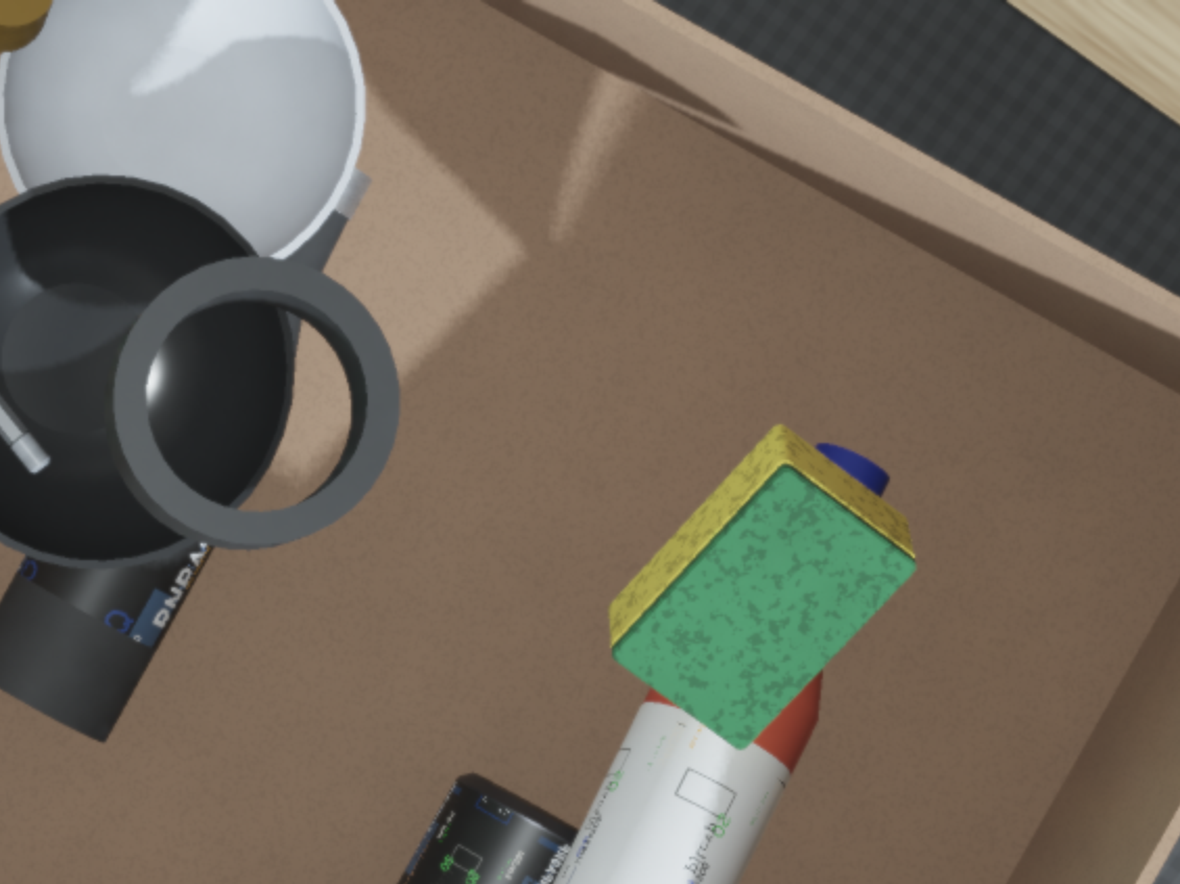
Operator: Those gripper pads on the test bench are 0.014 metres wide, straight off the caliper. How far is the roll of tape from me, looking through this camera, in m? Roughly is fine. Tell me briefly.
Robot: Estimated at 1.8 metres.
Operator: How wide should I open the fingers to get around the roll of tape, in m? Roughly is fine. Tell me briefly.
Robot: Somewhere near 0.1 metres.
